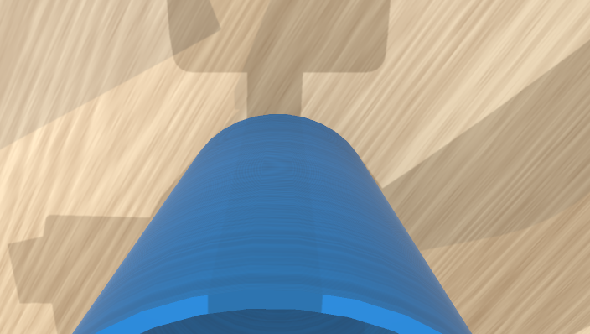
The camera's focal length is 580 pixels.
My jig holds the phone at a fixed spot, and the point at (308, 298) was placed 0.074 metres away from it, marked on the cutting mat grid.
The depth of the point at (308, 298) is 0.074 metres.
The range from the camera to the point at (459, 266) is 0.189 metres.
